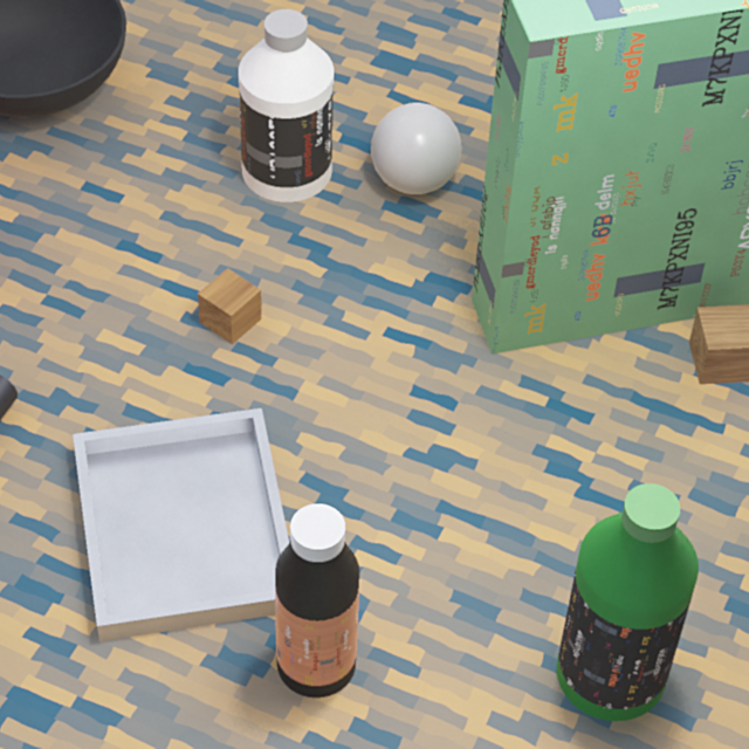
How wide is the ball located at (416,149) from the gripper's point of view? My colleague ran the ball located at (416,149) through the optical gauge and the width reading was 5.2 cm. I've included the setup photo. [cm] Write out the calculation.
True size ≈ 5.2 cm, as given
Answer: 5.2 cm
